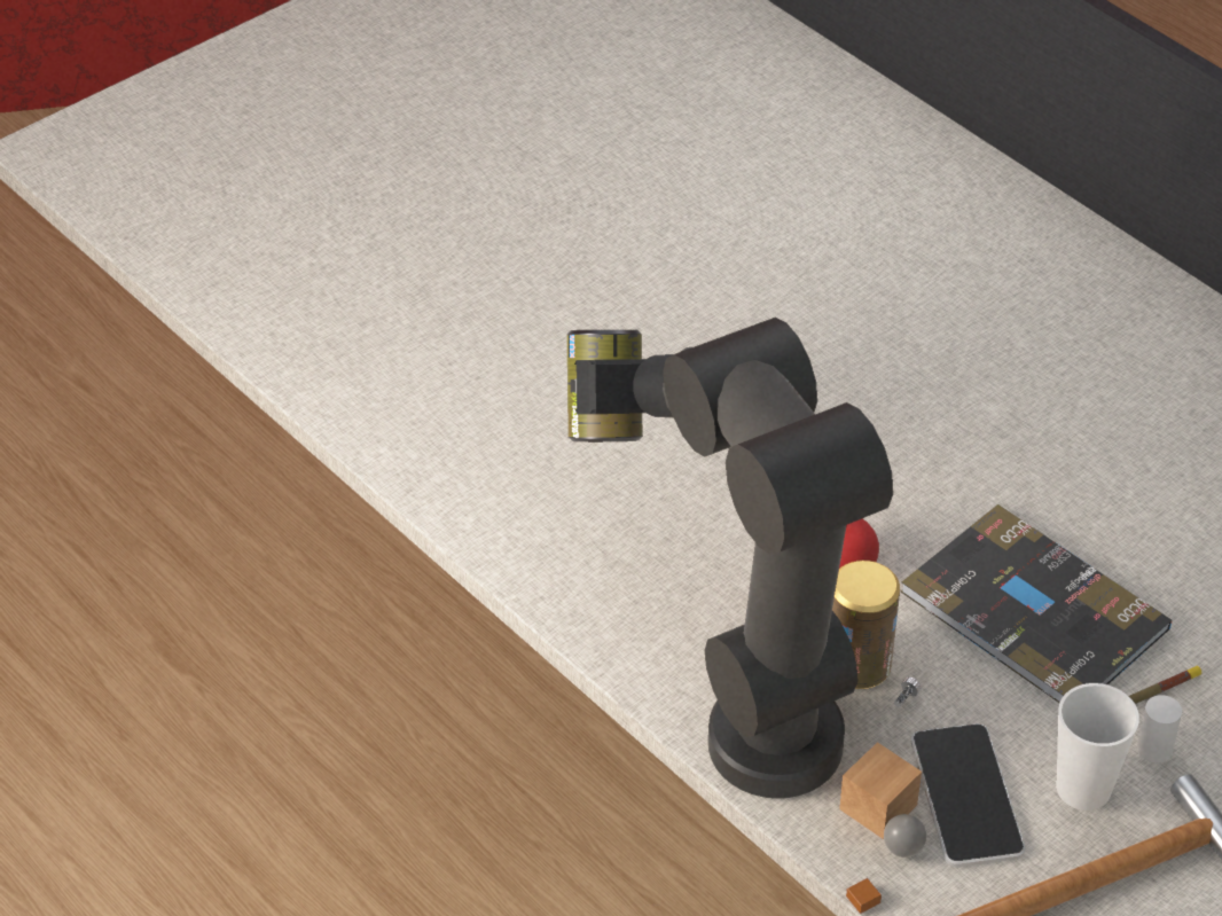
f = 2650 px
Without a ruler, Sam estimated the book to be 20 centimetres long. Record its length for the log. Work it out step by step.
Distance from the camera ≈ 266.0 cm
Edge pixels: (948, 544), (1125, 668)
Apparent size = √((1125 − 948)² + (668 − 544)²) = 216 px
Actual size = distance from the camera × apparent size ÷ focal length = 266.0 × 216 ÷ 2650 = 21.7 cm
